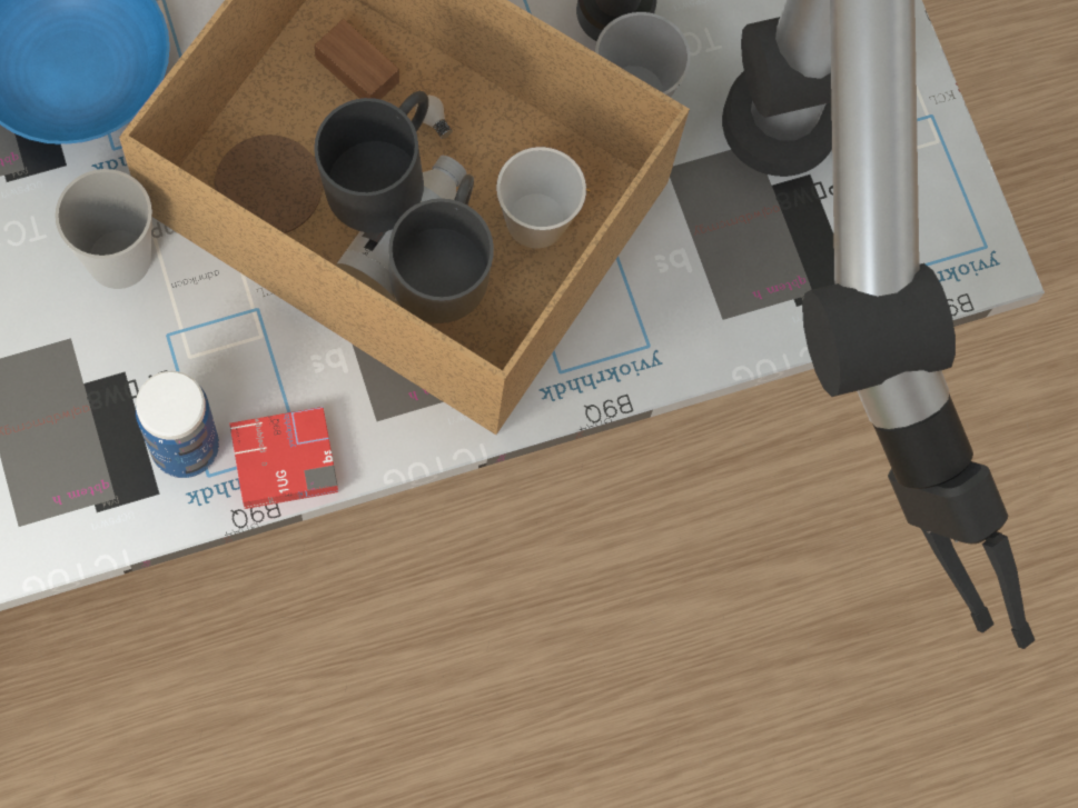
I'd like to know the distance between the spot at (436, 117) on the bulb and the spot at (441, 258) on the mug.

The distance is about 0.6 ft.

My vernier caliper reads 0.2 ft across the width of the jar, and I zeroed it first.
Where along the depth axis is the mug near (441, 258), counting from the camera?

6.6 ft from the camera.

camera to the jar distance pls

It's 6.2 ft away.

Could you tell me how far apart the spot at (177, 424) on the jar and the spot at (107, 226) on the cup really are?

Straight line: 0.9 ft.

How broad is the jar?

I'll go with the given 0.2 ft.

